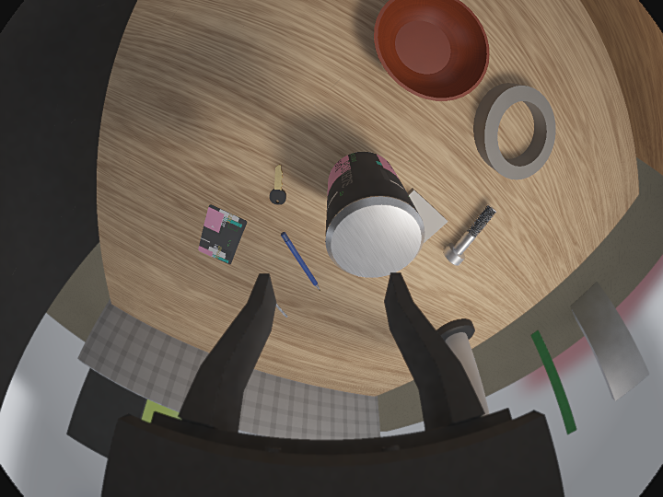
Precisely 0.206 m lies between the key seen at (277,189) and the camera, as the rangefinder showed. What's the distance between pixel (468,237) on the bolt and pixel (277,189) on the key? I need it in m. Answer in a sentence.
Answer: The 3D distance between pixel (468,237) on the bolt and pixel (277,189) on the key comes to 0.189 m.
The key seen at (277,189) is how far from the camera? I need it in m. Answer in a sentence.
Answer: The key seen at (277,189) is at a depth of 0.206 m.
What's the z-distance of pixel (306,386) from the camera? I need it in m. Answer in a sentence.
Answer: Along the camera's viewing axis, pixel (306,386) is 0.497 m out.
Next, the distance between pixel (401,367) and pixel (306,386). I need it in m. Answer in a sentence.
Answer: The vector from pixel (401,367) to pixel (306,386) has a length of 0.218 m.
